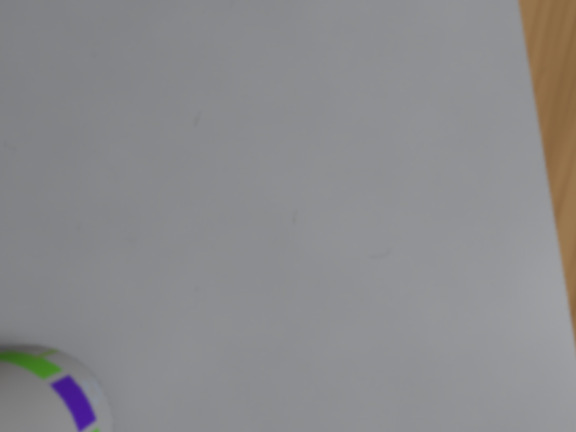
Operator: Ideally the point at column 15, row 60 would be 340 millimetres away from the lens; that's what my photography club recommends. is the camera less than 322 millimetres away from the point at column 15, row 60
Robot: Yep.
